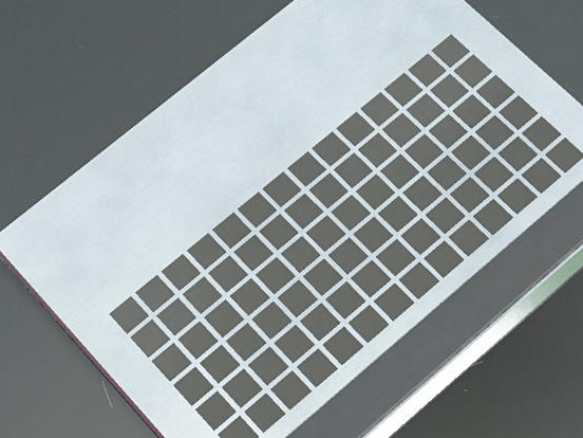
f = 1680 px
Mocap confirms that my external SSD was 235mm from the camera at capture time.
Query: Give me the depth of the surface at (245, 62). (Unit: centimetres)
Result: 100.3 centimetres.
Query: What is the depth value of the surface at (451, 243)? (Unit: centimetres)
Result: 94.4 centimetres.
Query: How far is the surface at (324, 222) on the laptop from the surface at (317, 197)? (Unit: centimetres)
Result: 1.7 centimetres.
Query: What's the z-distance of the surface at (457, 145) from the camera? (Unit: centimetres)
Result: 97 centimetres.
